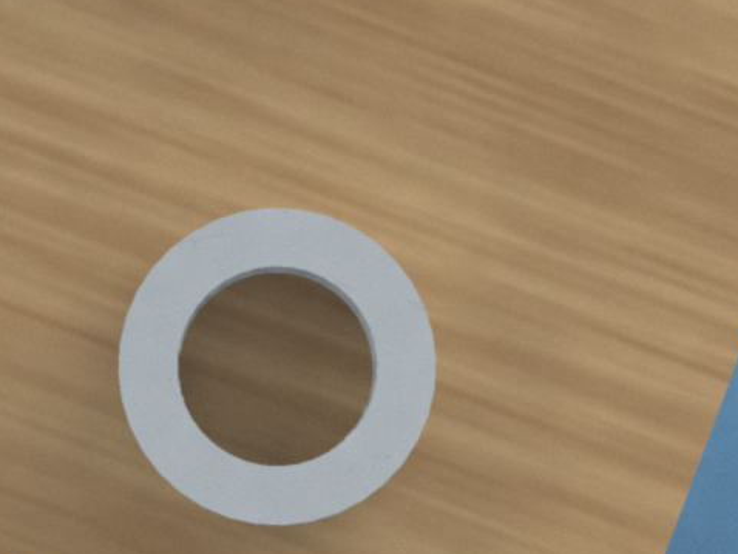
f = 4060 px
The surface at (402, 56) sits 67.1 centimeters from the camera.
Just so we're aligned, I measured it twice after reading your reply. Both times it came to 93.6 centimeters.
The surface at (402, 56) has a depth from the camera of 93.6 centimeters.
